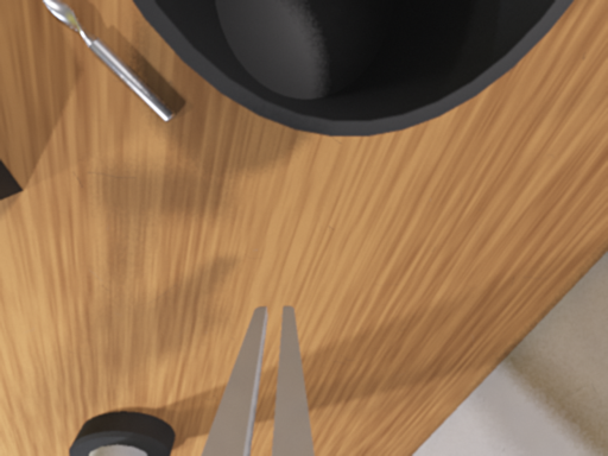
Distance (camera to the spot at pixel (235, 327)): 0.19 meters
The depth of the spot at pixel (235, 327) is 0.19 meters.
